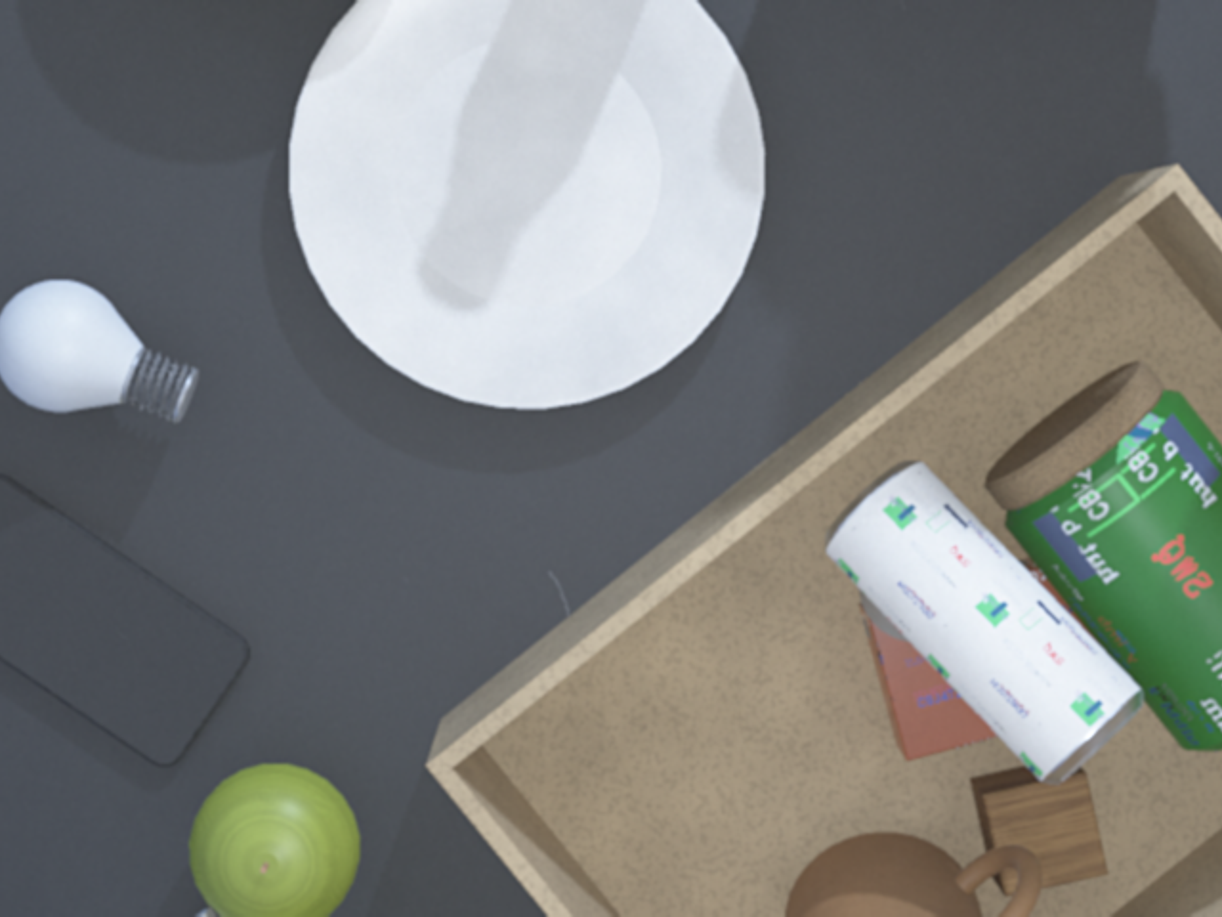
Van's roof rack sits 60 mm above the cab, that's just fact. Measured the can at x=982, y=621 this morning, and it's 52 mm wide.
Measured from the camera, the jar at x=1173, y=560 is 1115 mm away.
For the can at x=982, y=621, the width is 52 mm.
